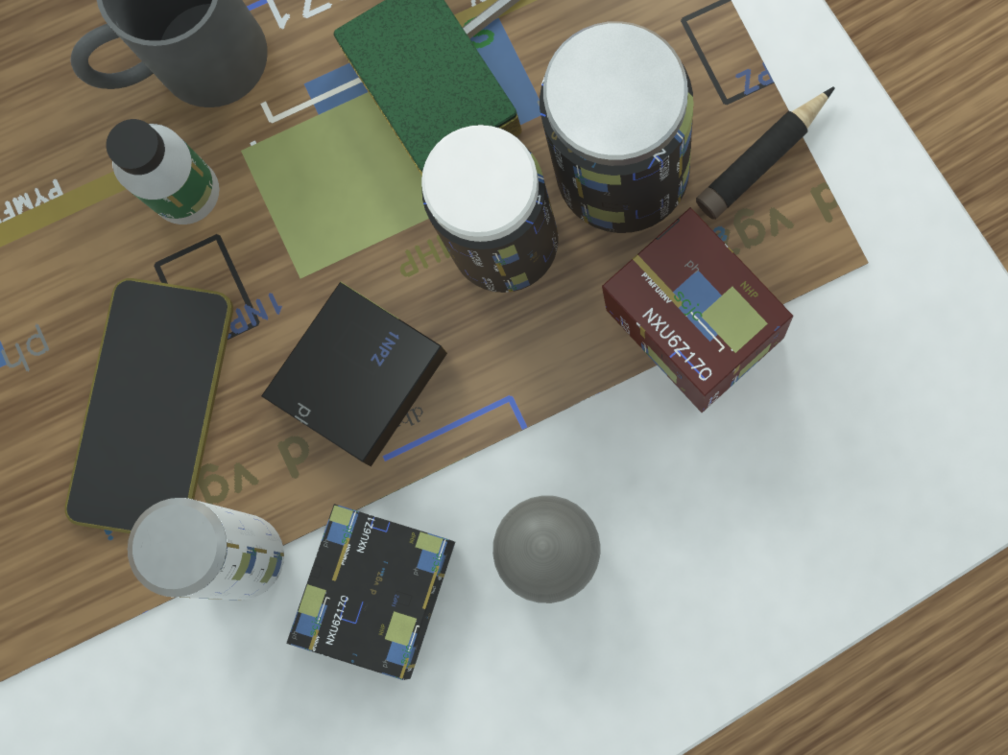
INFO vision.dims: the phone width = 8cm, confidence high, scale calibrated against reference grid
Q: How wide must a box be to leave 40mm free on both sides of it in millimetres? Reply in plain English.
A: That comes to 160mm.
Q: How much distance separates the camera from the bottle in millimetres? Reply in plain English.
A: That's 936mm.
